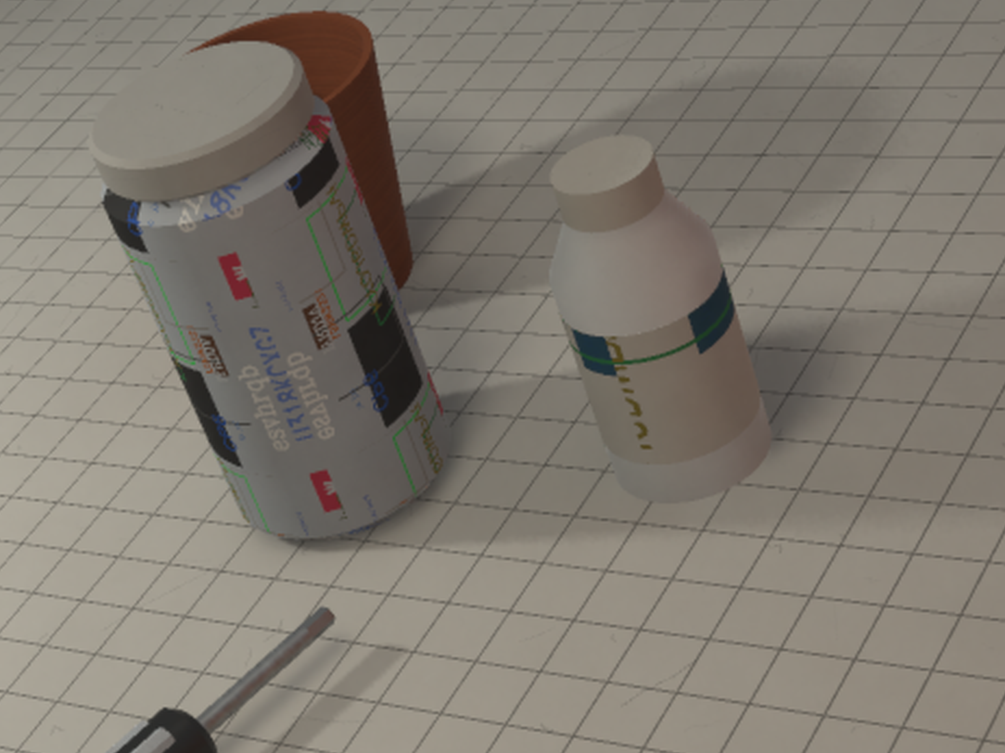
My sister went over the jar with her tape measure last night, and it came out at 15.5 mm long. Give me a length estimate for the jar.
That 15.5 mm doesn't fit this picture. I'd estimate 15.5 centimetres.
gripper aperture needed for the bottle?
4.8 centimetres
